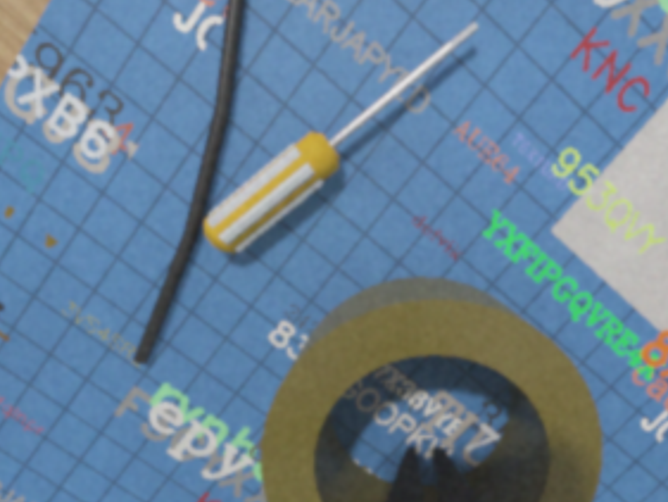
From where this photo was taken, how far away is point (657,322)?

~16.9 cm

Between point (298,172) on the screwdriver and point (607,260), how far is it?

~12.2 cm

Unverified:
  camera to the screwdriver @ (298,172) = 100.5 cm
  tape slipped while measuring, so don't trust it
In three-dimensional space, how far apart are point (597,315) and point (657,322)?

~2.5 cm

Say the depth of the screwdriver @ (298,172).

~16.4 cm

